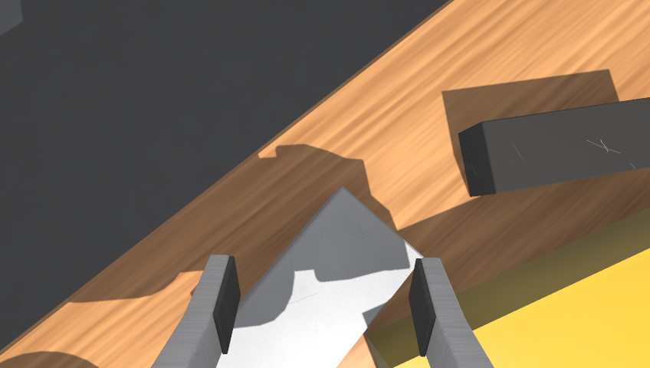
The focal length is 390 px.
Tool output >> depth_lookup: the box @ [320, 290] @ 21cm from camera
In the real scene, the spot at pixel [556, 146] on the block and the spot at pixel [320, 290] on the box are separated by 16cm, point to point.
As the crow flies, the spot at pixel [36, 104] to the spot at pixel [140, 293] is 142cm.
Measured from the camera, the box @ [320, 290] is 21cm away.
